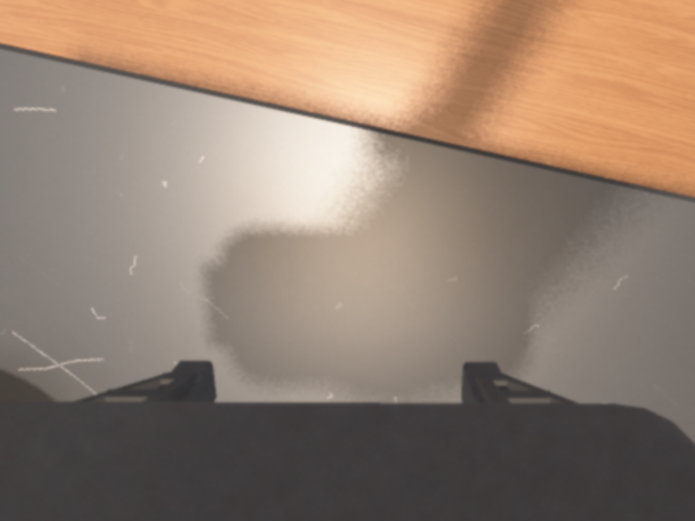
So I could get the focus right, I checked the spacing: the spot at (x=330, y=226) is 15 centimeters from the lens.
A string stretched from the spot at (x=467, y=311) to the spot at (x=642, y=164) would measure 87.8 centimeters.
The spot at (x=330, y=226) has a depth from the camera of 15 centimeters.
